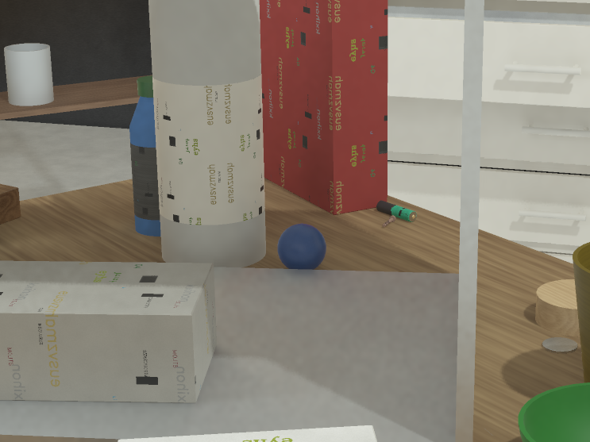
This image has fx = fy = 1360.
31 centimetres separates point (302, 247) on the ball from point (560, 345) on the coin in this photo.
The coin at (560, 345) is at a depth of 124.9 centimetres.
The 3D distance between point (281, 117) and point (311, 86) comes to 9.9 centimetres.
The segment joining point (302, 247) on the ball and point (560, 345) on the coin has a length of 31 centimetres.
